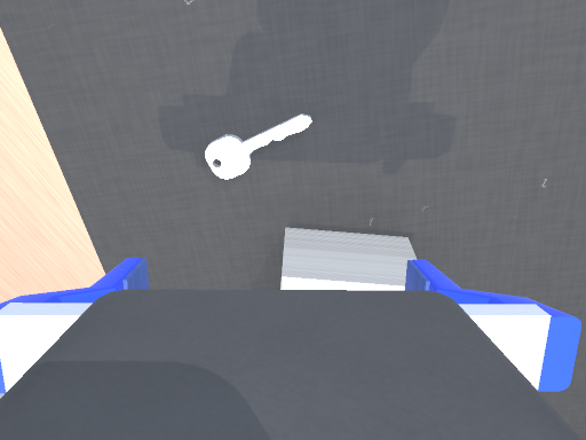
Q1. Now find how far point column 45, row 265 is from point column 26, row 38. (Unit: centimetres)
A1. Around 11.2 centimetres.

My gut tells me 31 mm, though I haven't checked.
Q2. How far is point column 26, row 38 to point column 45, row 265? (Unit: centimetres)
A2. roughly 11.2 centimetres

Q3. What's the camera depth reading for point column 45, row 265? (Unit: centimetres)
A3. 22.7 centimetres from the camera.

